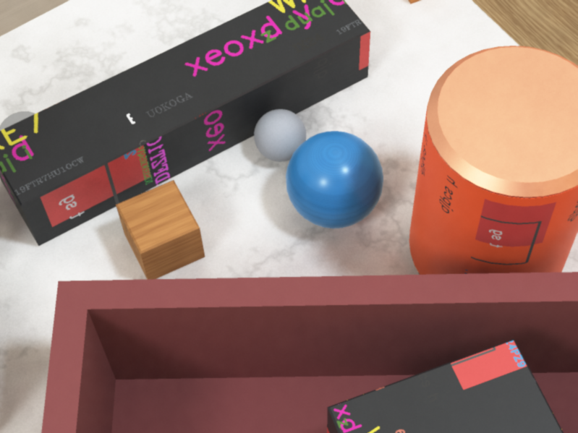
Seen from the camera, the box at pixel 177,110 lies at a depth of 538 mm.
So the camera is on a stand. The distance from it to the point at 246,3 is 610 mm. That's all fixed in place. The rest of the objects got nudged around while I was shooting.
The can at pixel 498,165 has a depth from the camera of 424 mm.
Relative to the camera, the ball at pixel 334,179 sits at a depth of 501 mm.
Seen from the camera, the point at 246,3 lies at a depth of 610 mm.
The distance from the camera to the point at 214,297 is 437 mm.
